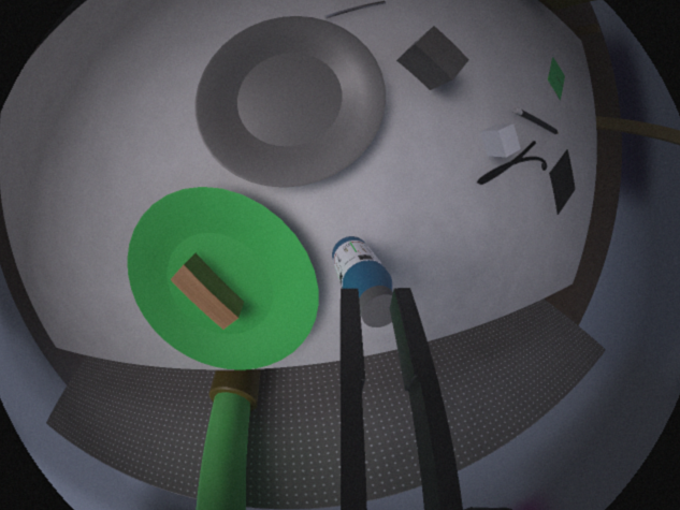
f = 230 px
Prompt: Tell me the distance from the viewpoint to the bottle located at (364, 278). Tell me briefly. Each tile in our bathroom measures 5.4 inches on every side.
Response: About 6.9 inches from the camera.

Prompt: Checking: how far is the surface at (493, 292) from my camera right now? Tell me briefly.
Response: Estimated at 13.3 inches.

